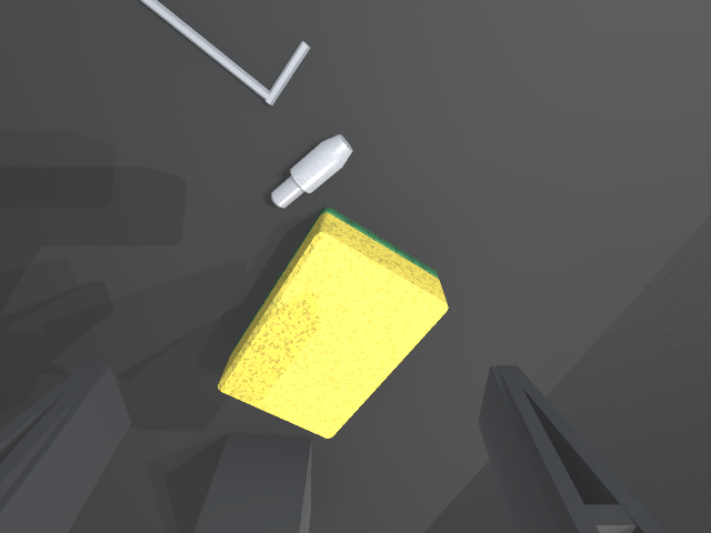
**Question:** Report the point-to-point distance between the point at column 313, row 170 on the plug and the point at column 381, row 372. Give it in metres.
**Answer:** 0.092 m.

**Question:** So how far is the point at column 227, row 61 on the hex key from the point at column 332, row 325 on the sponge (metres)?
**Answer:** 0.108 m.

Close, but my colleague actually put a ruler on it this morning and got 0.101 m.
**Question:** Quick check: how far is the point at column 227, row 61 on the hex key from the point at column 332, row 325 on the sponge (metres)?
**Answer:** 0.101 m.

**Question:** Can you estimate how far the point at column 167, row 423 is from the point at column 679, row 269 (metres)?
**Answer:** 1.013 m.

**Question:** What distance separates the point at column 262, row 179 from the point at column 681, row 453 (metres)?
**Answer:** 1.457 m.

